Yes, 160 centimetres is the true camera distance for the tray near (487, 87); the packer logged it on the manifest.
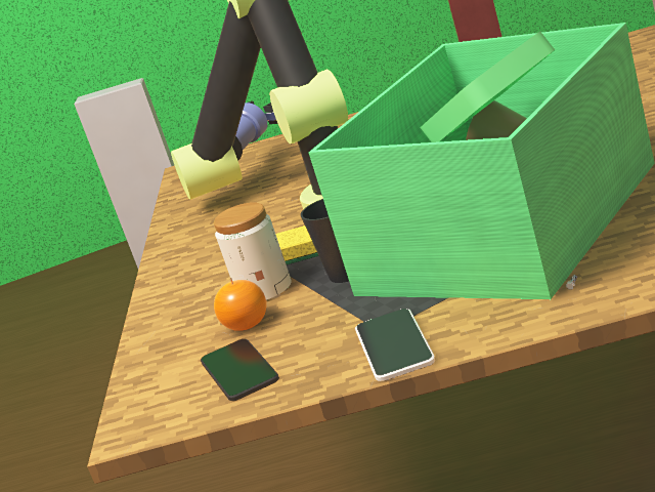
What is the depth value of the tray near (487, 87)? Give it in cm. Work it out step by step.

Distance ≈ 160.0 cm (given)
Answer: 160.0 cm
